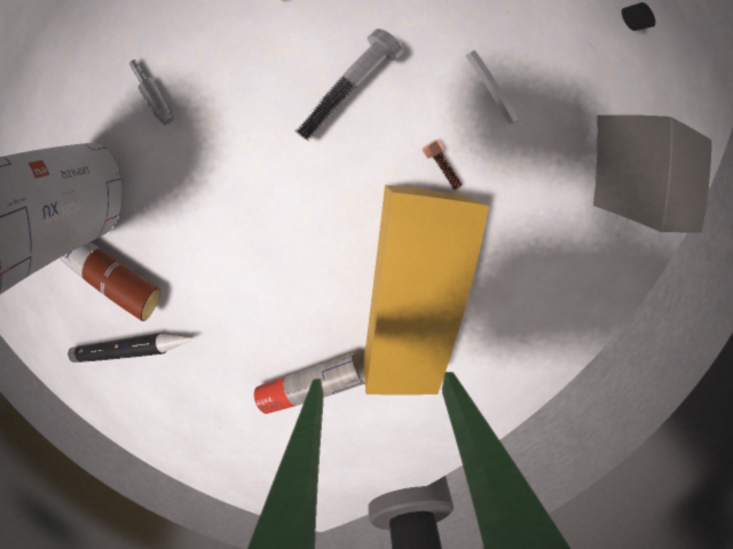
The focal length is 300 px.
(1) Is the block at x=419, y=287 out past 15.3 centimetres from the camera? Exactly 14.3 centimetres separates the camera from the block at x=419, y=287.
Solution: No
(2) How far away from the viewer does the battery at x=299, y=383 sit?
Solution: 18.2 centimetres
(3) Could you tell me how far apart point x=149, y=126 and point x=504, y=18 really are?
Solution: 21.6 centimetres
